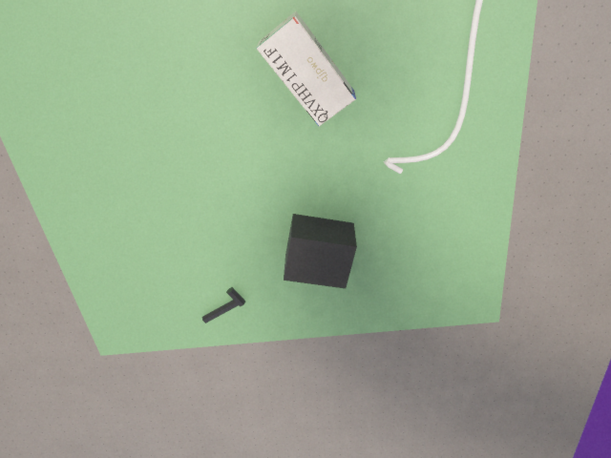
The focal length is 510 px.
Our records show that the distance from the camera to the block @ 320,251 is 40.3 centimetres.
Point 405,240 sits 44.1 centimetres from the camera.
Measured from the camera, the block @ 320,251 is 40.3 centimetres away.
